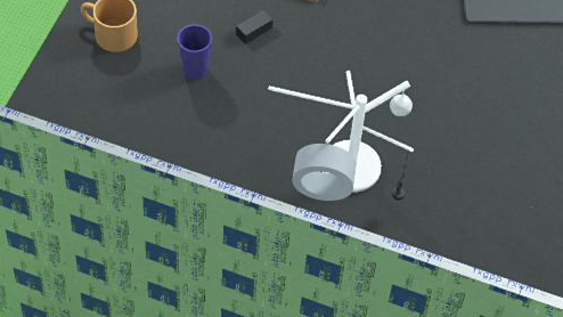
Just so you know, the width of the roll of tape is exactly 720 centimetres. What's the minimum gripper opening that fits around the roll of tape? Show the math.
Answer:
720 centimetres can't be right, so I'll go by the picture.
Distance from the camera ≈ 251.5 cm
Edge pixels: (294, 167), (353, 177)
Size in pixels = √((353 - 294)² + (177 - 167)²) = 60 px
Focal length ≈ 1440 px
Actual size = distance from the camera · size in pixels / focal length = 251.5 · 60 / 1440 = 10.5 cm
